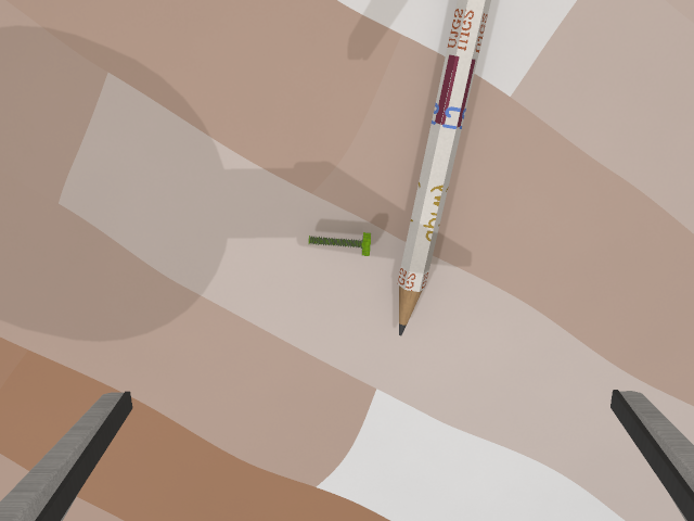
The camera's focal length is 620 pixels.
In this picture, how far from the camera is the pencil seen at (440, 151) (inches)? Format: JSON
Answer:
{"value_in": 6.9}
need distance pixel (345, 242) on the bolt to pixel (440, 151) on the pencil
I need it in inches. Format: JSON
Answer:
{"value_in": 1.6}
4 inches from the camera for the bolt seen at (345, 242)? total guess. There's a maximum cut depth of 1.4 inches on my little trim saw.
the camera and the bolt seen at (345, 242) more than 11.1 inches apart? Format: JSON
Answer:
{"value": false}
